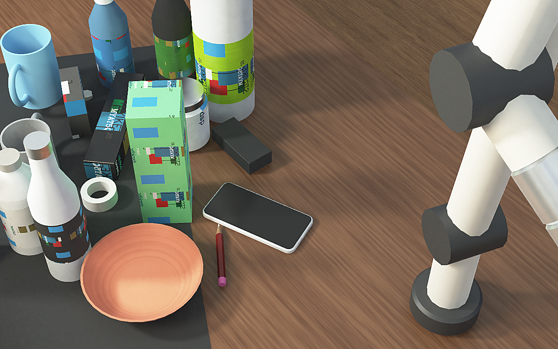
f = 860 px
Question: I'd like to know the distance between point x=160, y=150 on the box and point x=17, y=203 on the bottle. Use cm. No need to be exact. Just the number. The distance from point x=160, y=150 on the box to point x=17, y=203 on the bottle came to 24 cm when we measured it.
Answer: 24

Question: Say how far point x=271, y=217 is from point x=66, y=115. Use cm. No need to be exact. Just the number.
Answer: 49

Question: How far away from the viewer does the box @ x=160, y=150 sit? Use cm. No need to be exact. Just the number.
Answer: 137

